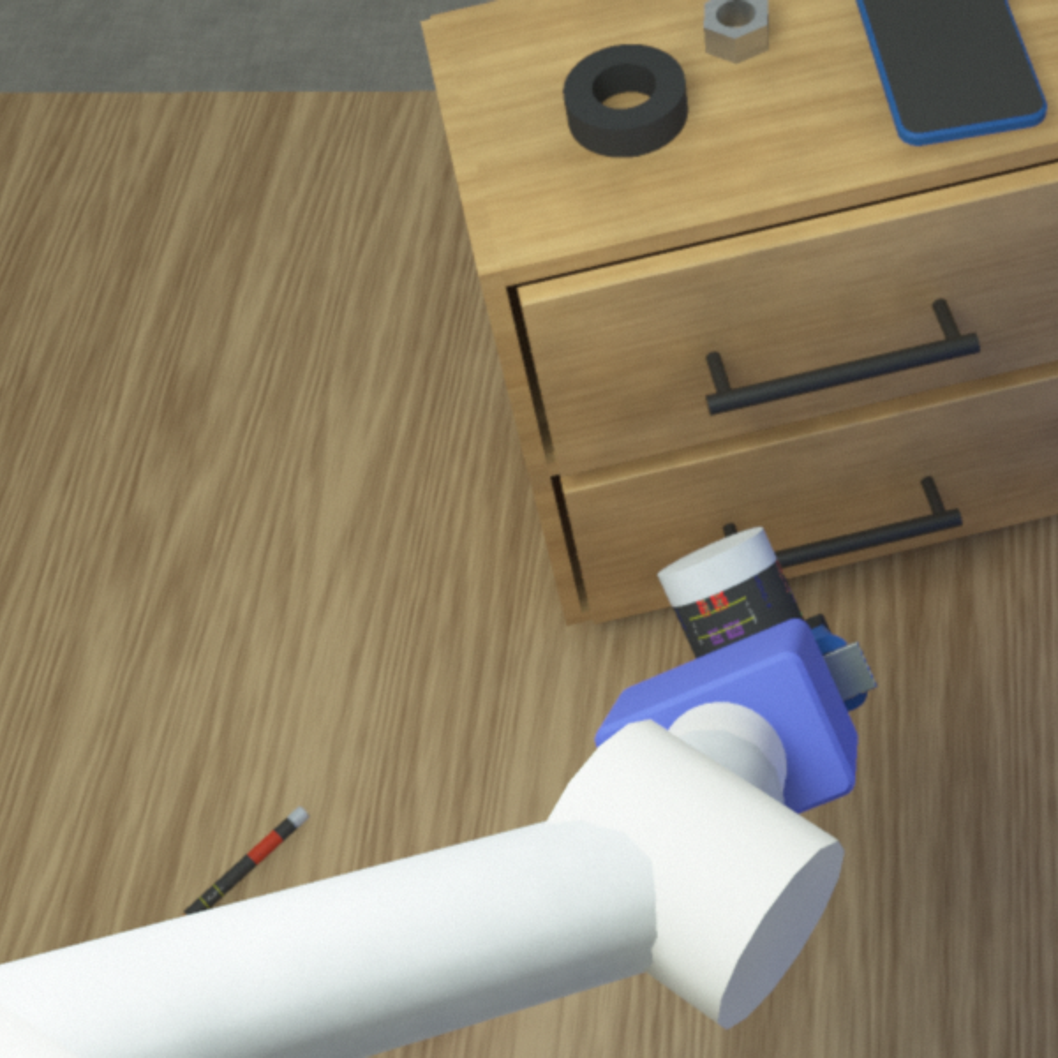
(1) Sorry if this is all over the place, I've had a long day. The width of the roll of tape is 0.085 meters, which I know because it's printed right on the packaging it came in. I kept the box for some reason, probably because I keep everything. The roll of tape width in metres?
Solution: 0.085
